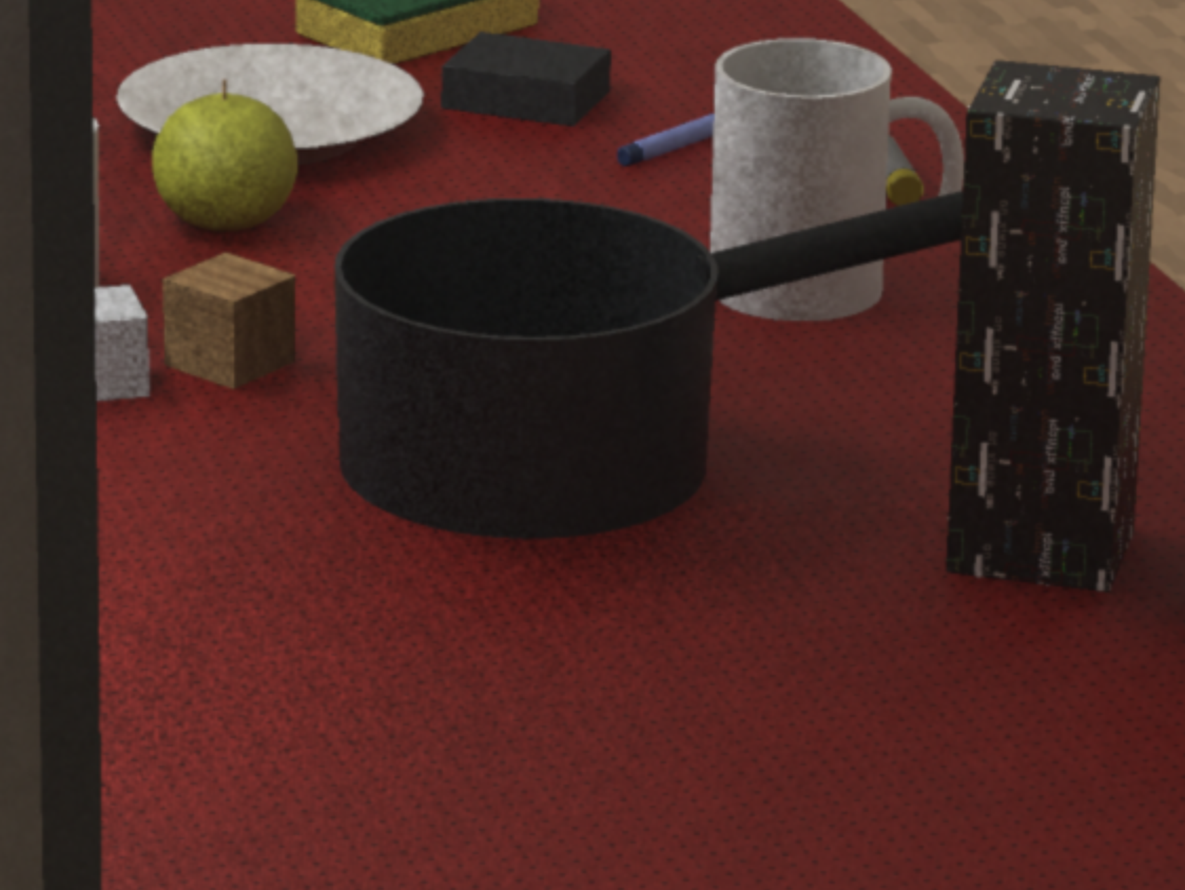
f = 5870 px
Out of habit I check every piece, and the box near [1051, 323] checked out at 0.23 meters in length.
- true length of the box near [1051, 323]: 0.23 meters
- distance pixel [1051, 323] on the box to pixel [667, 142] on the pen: 0.57 meters
